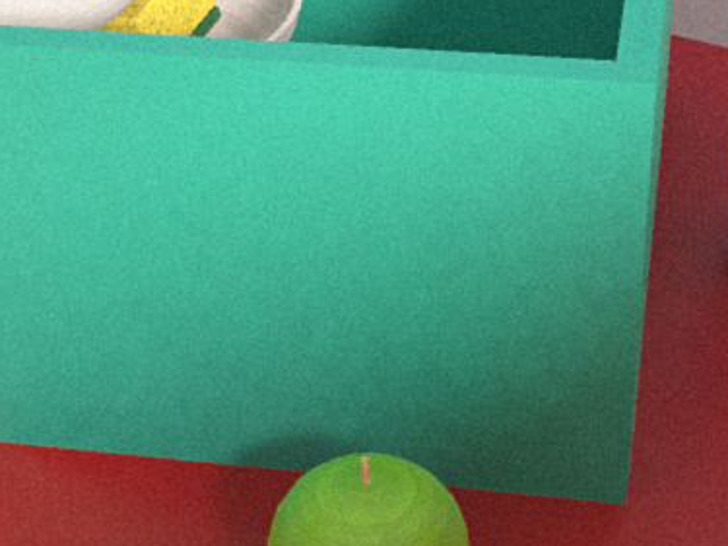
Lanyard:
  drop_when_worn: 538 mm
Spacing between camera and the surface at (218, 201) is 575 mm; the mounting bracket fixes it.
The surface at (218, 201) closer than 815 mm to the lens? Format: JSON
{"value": true}
